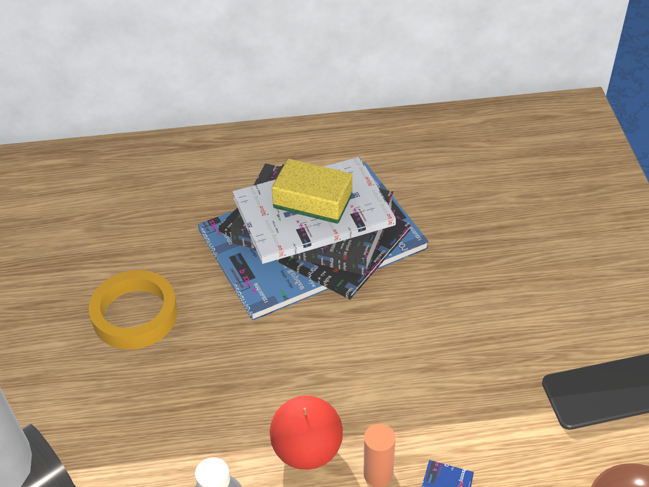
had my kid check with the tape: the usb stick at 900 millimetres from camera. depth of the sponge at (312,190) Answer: roughly 1191 millimetres
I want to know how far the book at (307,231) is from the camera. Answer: roughly 1196 millimetres
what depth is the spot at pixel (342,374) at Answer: roughly 1134 millimetres
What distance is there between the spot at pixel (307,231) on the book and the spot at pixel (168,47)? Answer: roughly 338 millimetres
